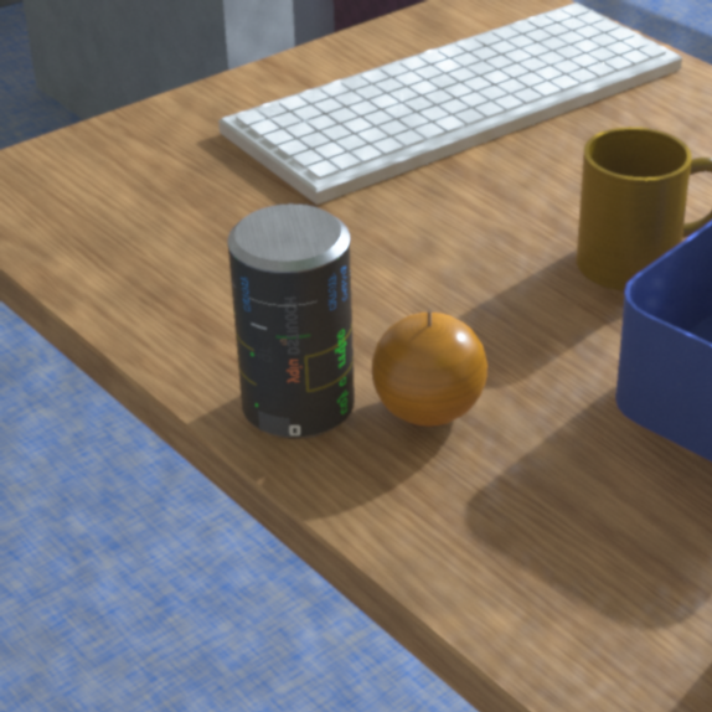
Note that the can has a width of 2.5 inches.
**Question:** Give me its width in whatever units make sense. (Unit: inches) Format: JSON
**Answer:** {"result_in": 2.5}

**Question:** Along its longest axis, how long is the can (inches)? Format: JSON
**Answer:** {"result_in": 5.2}

